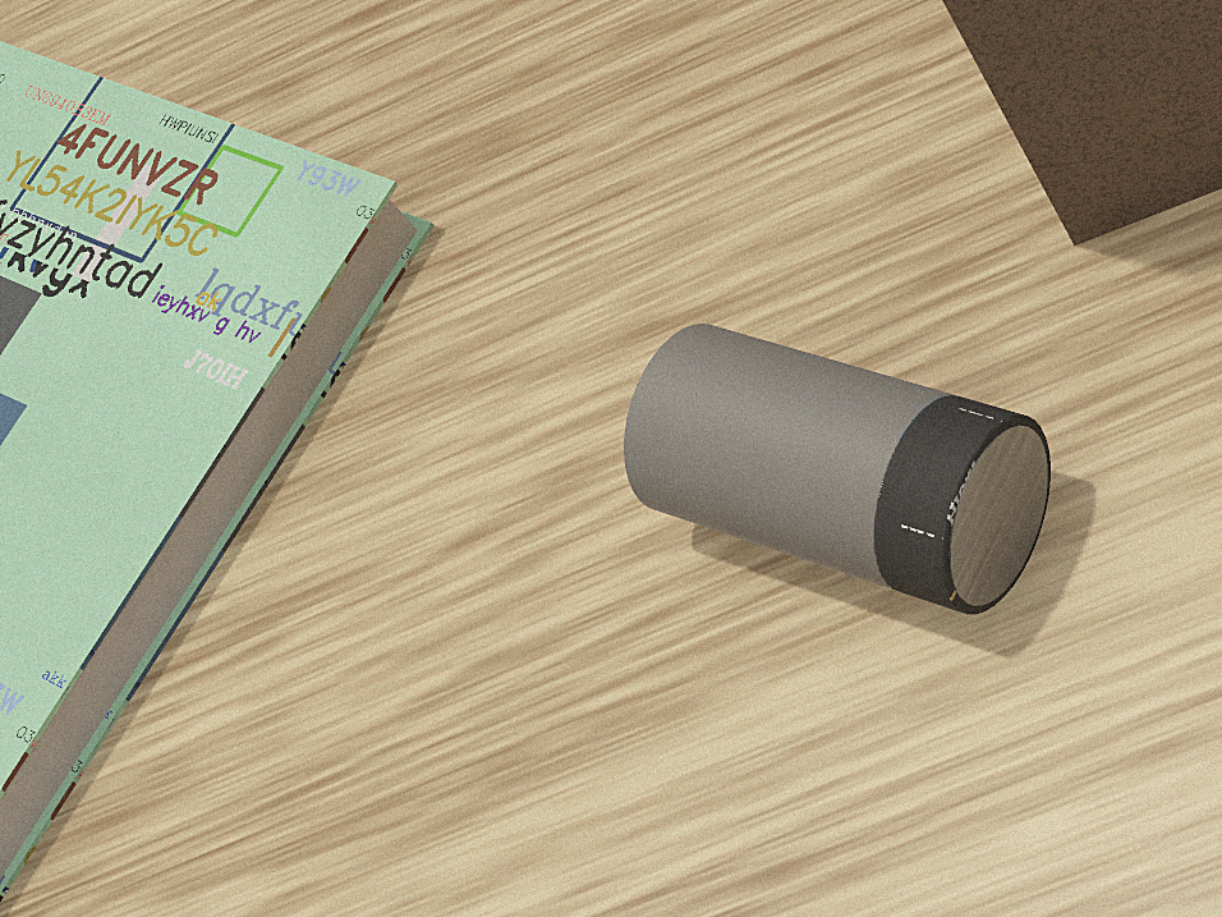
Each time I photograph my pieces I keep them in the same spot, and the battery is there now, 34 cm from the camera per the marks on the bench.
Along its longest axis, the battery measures 6 cm.
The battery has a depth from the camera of 34 cm.
